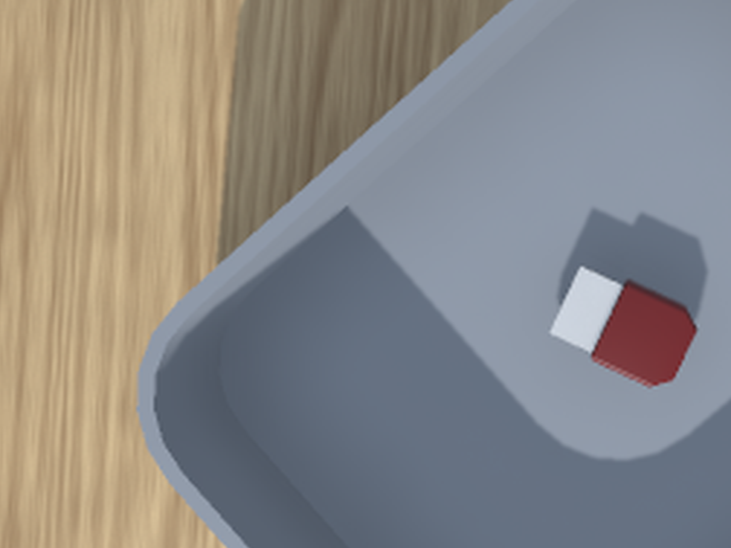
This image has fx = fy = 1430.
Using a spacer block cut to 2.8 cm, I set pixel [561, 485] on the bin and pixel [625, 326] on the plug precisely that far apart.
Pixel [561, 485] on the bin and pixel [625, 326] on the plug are 2.8 cm apart.
